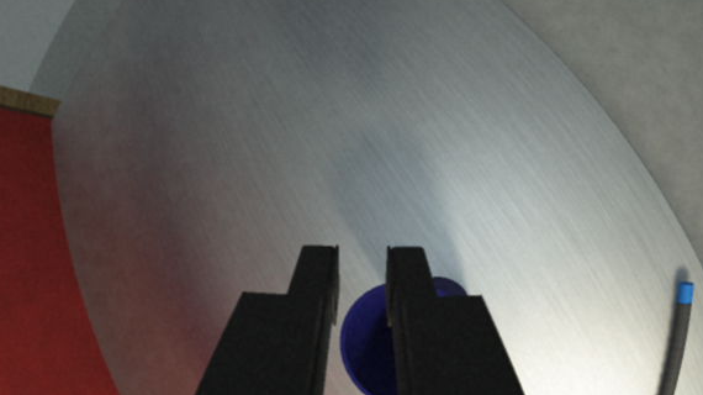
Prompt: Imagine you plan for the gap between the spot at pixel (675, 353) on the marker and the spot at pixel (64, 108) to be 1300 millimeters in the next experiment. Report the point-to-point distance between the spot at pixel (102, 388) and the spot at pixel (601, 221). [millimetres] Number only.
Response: 659

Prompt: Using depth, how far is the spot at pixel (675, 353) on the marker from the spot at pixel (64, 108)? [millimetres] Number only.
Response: 969

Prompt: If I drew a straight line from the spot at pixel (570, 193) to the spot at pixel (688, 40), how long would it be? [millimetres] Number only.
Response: 1334

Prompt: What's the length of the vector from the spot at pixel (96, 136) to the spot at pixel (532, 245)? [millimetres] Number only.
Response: 611

